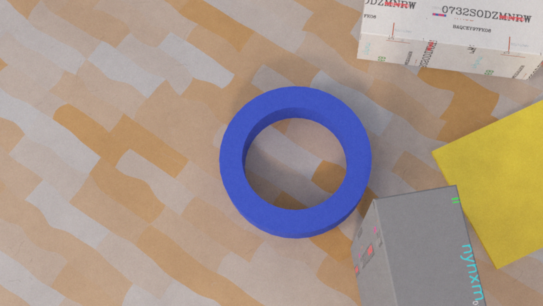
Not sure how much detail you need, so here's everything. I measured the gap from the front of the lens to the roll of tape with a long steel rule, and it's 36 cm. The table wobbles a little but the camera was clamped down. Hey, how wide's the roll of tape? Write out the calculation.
Distance from the camera ≈ 36.0 cm (from the question)
Edges: (228, 195), (364, 127)
Span in the image = sqrt((364 - 228)^2 + (195 - 127)^2) = 152 px
Focal length ≈ 650 px
True span = distance from the camera * span in the image / focal length = 36.0 * 152 / 650 = 8.4 cm
